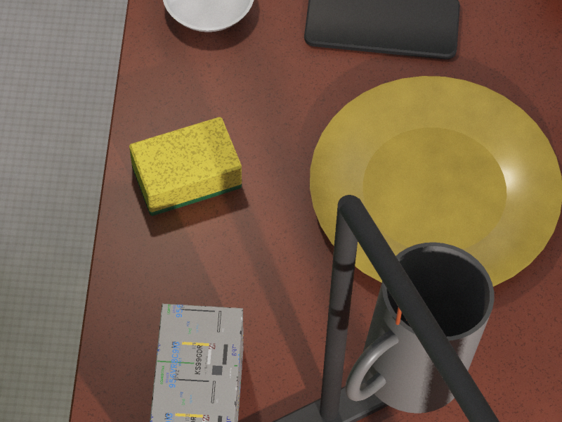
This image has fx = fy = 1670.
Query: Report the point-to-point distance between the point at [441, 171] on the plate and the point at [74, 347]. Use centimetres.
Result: Approx. 102.3 centimeters
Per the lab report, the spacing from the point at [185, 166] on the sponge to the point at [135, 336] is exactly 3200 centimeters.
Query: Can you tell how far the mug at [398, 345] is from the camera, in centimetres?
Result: Approx. 112 centimeters
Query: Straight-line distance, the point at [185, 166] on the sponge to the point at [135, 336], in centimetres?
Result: 3200 centimeters can't be right. It looks like about 15.9 centimeters.
